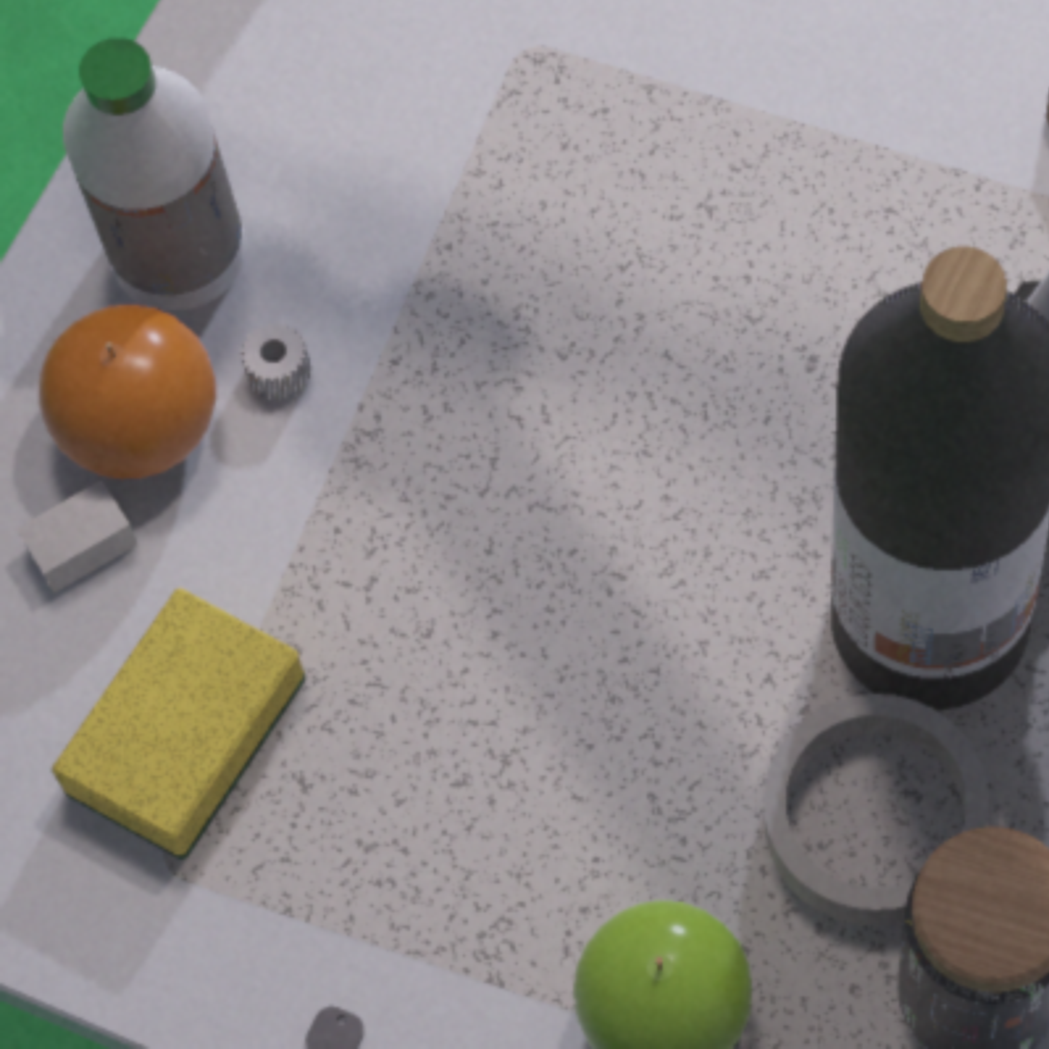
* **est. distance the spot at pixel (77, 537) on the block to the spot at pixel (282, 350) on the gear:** 0.13 m
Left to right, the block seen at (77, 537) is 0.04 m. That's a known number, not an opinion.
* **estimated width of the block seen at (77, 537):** 0.04 m
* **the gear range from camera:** 1.45 m
